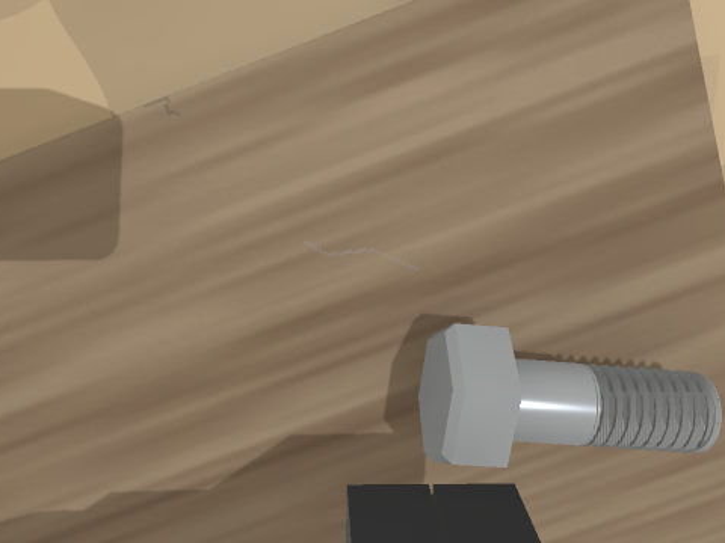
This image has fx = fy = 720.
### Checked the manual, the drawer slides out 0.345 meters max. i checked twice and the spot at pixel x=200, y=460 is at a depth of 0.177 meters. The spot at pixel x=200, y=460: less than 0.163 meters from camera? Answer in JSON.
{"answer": false}

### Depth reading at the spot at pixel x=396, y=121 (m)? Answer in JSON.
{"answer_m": 0.157}

